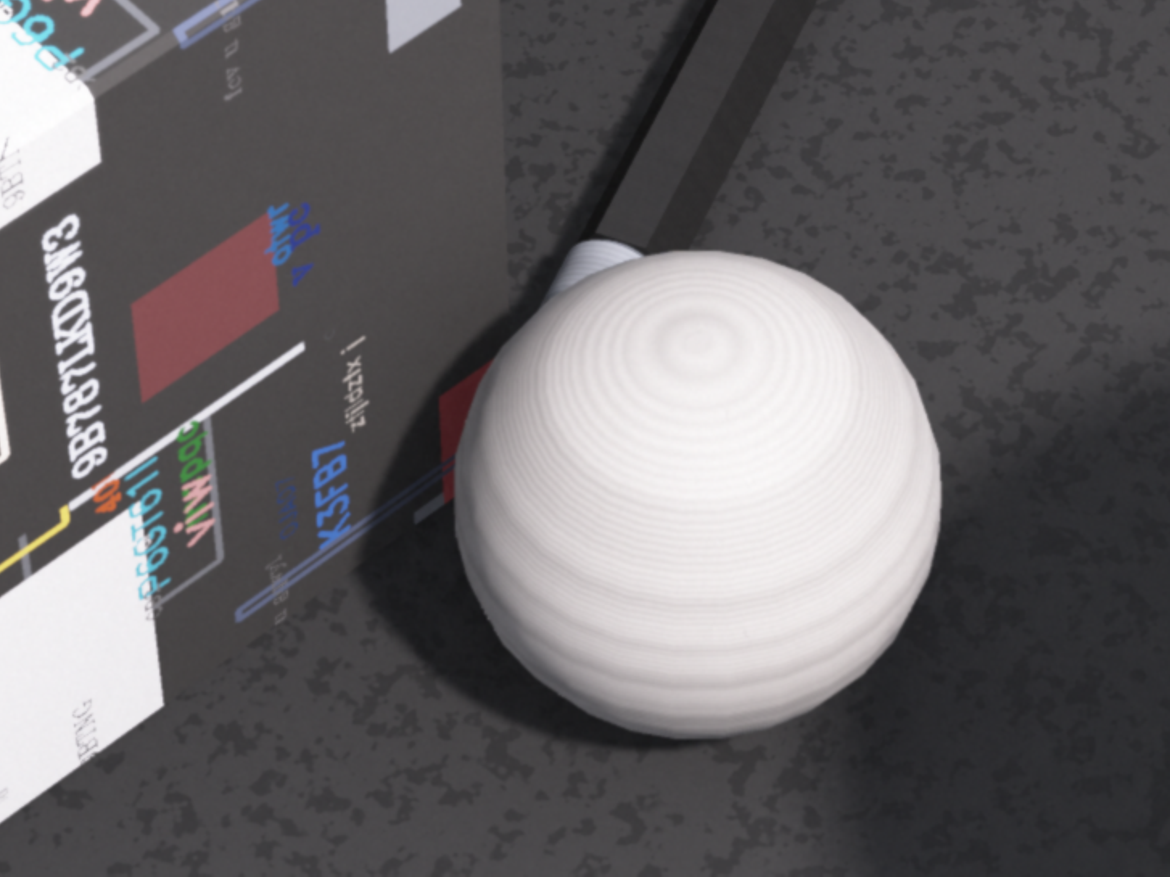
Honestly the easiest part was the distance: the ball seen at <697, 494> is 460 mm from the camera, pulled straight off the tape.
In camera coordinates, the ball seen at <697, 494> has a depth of 460 mm.
